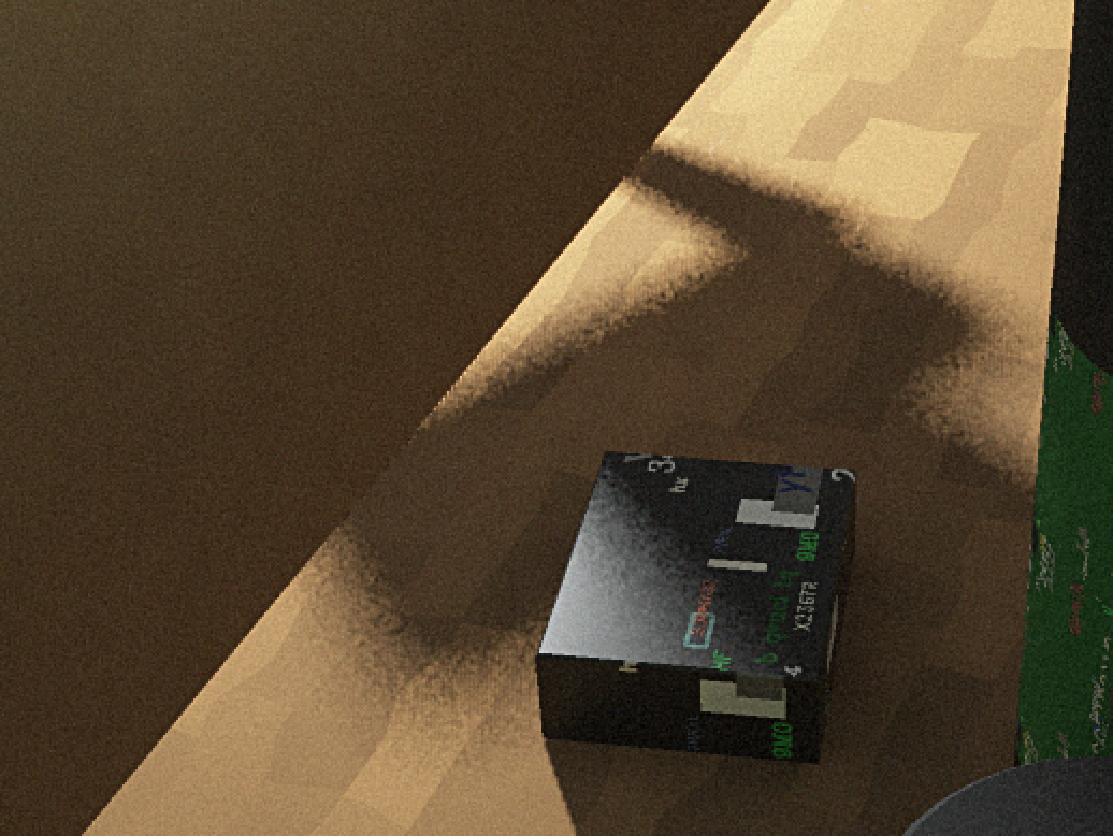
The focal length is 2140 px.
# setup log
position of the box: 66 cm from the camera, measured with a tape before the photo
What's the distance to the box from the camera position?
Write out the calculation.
Distance from the camera = 66.0 cm (your figure)
There's nothing to calculate: the depth is 66.0 cm.
